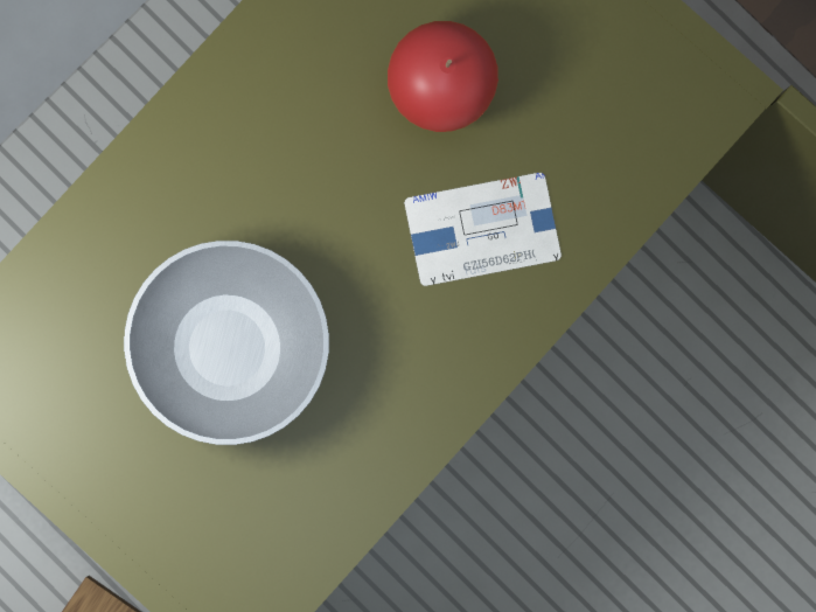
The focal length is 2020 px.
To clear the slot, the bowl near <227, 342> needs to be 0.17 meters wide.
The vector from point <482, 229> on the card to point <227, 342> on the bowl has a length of 0.17 meters.
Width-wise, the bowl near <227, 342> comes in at 0.12 meters.
